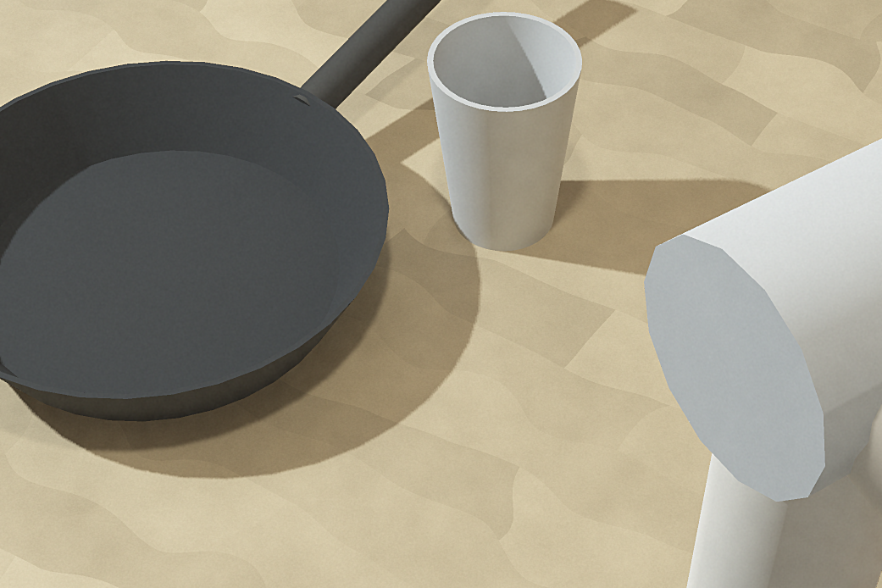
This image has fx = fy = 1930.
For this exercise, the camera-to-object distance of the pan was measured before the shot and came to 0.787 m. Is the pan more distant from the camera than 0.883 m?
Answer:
no
